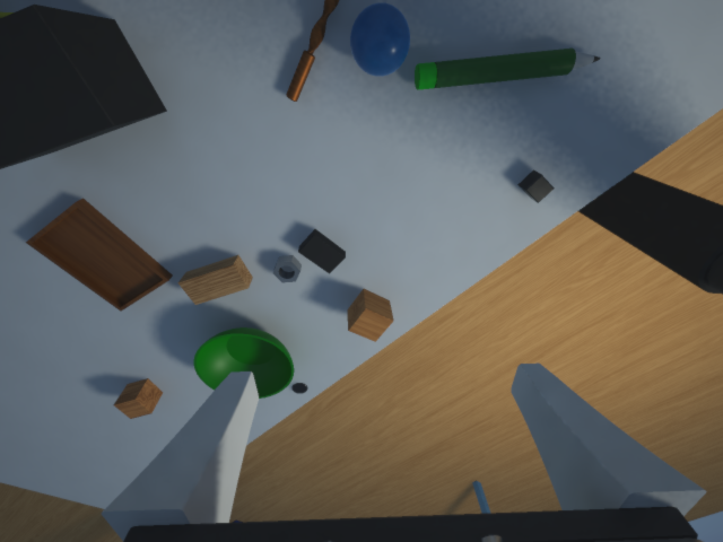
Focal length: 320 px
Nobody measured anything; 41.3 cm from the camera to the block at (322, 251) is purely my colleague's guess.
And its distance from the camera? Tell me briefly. Maybe 32.8 cm.
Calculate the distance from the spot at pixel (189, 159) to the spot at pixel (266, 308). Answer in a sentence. I get 17.8 cm.
